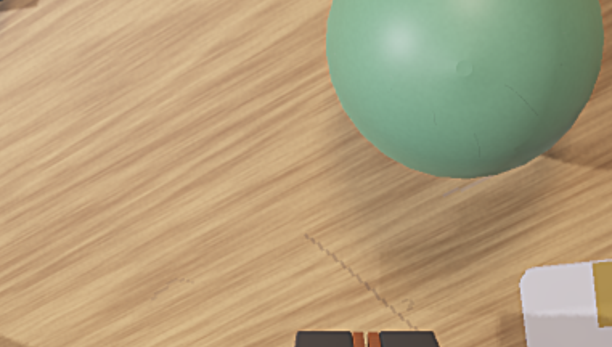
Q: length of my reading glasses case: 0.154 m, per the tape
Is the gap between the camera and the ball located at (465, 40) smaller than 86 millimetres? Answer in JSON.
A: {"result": false}
